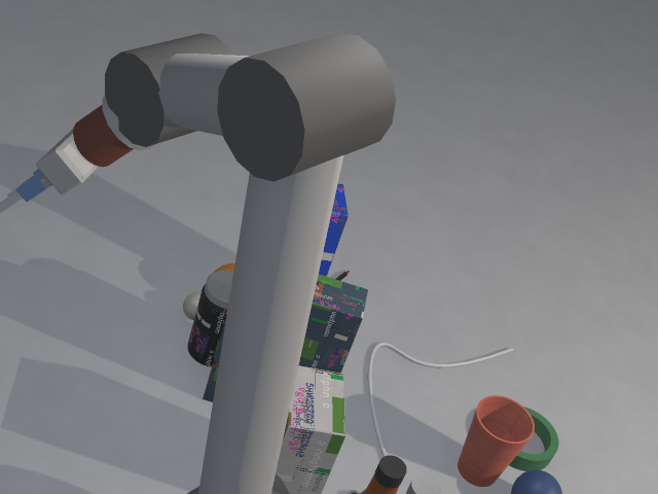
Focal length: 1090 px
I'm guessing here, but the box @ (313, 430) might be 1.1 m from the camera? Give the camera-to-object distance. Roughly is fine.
roughly 1.23 m
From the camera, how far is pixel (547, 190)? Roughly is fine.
roughly 2.06 m
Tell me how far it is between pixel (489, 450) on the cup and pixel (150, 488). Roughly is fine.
roughly 0.43 m
